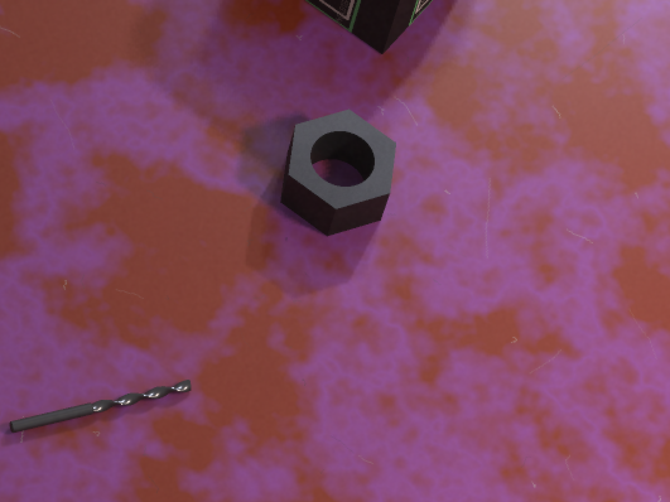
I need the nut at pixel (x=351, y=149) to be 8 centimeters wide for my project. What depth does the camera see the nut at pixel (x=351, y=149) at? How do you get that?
Actual size: about 4.0 cm
Edge pixels: (285, 165), (391, 179)
Size in the image = sqrt((391 - 285)^2 + (179 - 165)^2) = 107 px
Focal length: about 3650 px
Depth = focal length * actual size / size in the image = 3650 * 4.0 / 107 = 136.4 cm
